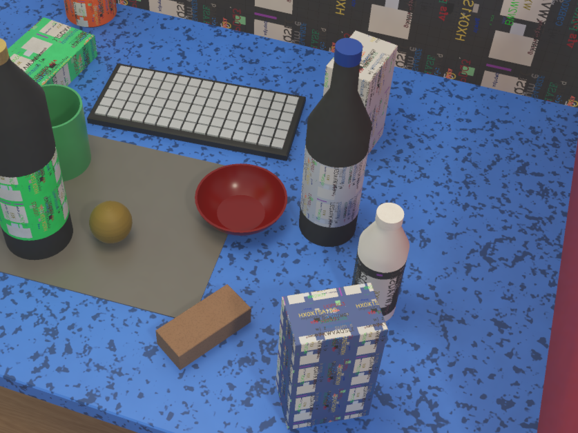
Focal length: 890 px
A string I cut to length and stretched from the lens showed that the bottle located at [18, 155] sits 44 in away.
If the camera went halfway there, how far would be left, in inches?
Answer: It works out to 22 in.
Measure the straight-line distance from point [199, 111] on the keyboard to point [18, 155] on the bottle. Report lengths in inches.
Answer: 16.2 in
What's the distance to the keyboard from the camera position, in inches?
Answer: 57.6 in from the camera.
